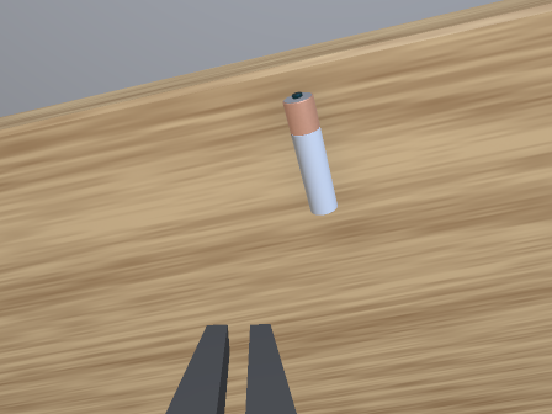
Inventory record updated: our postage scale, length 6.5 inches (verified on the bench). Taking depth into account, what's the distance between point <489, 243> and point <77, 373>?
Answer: 8.1 inches.
